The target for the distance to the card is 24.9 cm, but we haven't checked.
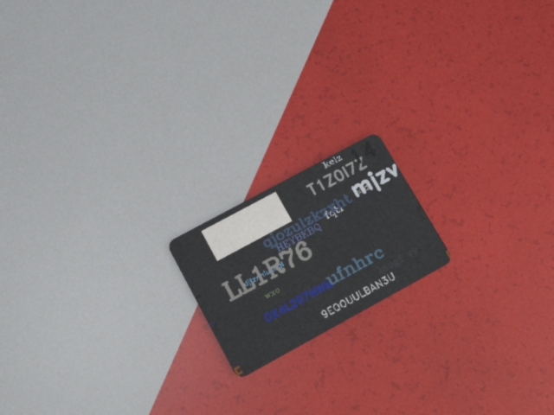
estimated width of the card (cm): 5.4
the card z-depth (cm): 30
